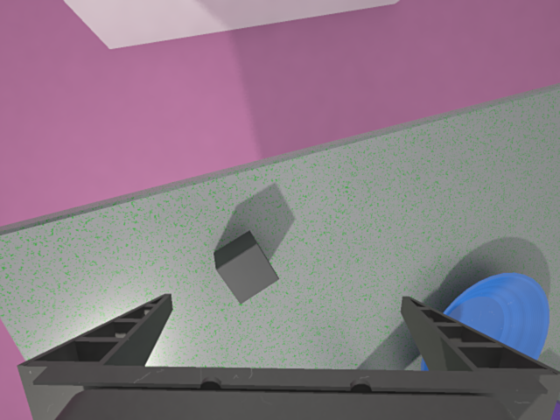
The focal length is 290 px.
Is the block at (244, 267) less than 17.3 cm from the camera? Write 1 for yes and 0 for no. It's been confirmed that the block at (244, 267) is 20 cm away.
0
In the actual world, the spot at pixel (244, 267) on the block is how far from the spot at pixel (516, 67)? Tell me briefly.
167.1 cm
